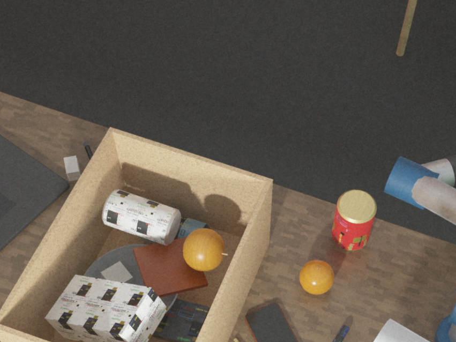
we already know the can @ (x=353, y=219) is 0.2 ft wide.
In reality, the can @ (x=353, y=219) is 0.2 ft wide.
